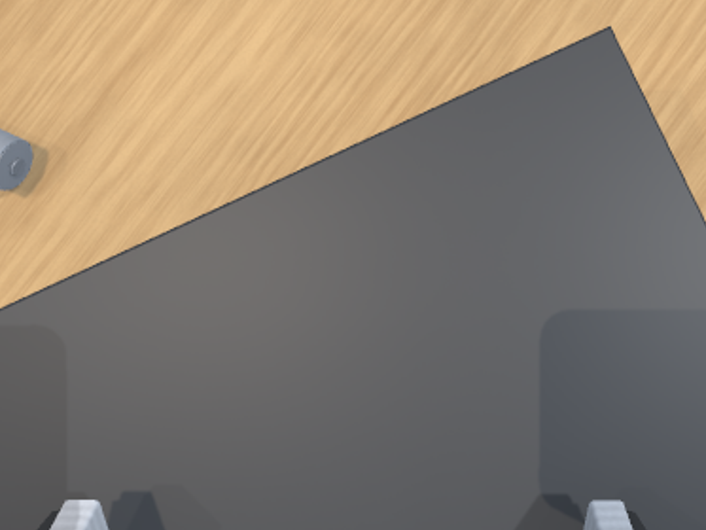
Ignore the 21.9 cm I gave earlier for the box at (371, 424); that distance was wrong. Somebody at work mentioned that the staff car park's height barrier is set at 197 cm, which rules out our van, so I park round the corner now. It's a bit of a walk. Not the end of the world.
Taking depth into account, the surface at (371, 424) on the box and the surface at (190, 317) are 4.3 cm apart.
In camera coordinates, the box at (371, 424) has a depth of 13.8 cm.
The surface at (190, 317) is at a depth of 14.4 cm.
